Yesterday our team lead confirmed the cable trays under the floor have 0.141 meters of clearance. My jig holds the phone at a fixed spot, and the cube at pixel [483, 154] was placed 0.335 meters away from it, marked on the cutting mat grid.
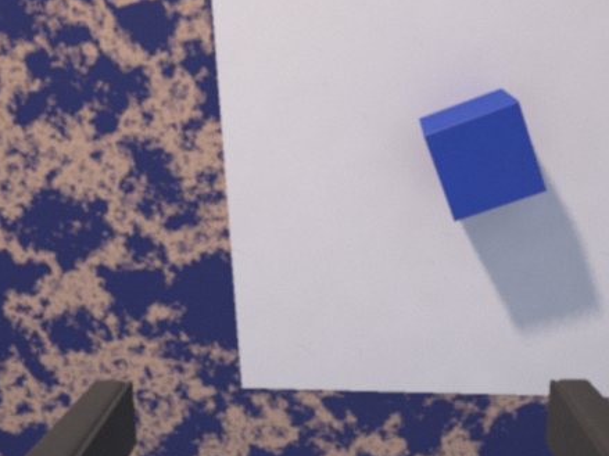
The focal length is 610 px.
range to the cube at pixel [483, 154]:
0.335 meters.
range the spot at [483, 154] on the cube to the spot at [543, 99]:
0.074 meters.
